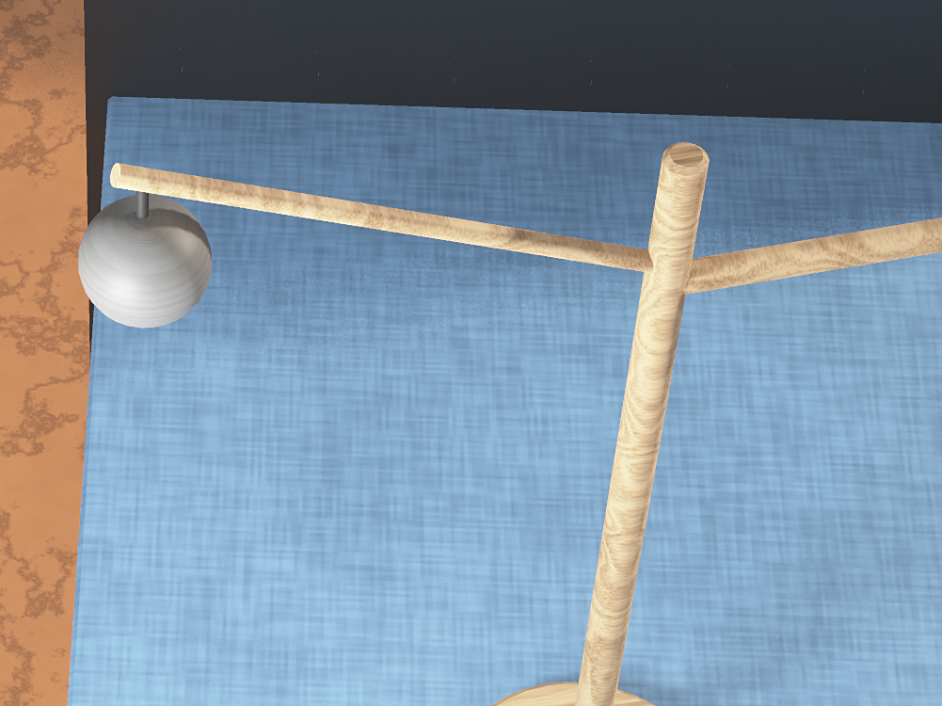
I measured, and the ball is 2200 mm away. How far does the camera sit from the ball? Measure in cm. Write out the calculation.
Depth: about 220.0 cm (given)
Answer: 220.0 cm
